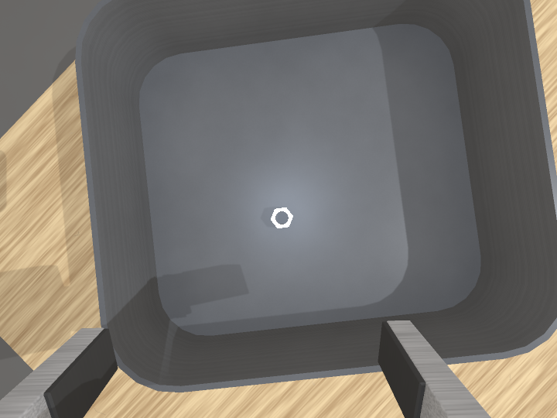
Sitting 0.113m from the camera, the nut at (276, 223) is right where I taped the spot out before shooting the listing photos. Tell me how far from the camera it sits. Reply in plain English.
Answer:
The distance from the camera to the nut at (276, 223) is 0.113m.
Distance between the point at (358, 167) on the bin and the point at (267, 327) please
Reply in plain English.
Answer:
In the real scene, the point at (358, 167) on the bin and the point at (267, 327) are separated by 0.09m, point to point.
